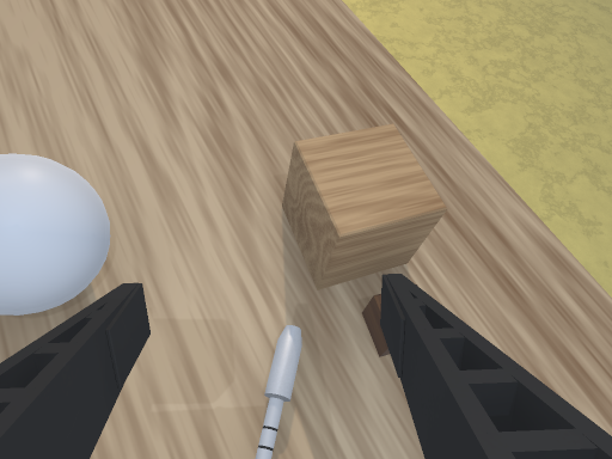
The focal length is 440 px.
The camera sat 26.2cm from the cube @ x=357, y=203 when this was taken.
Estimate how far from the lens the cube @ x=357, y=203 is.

26.2cm.

